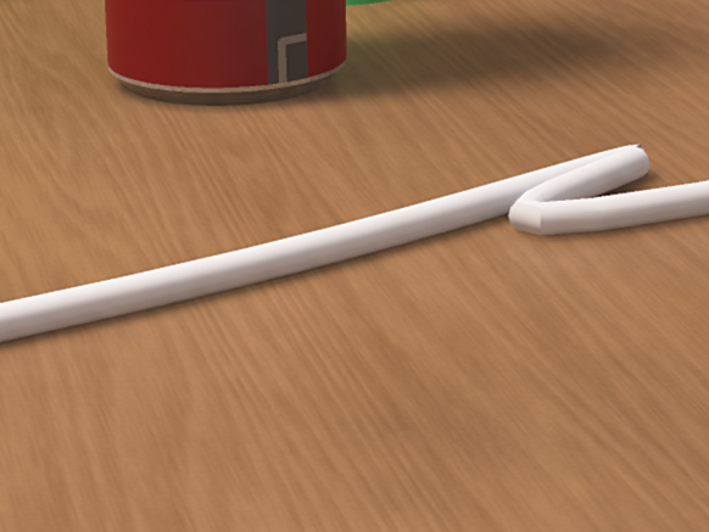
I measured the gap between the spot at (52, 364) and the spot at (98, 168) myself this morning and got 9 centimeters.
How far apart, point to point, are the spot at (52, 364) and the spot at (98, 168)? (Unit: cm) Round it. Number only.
9

